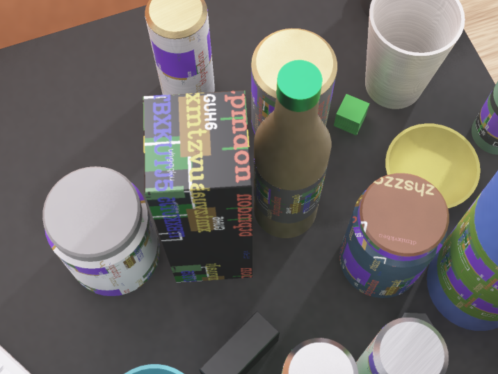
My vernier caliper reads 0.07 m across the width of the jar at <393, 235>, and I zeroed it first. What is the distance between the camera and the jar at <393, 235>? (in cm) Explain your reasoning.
True size ≈ 7.0 cm, as given
Opposite edges: (354, 207), (429, 263)
Size in pixels = √((429 − 354)² + (263 − 207)²) = 94 px
Focal length ≈ 730 px
Depth = focal length × true size / size in pixels = 730 × 7.0 / 94 = 54.4 cm
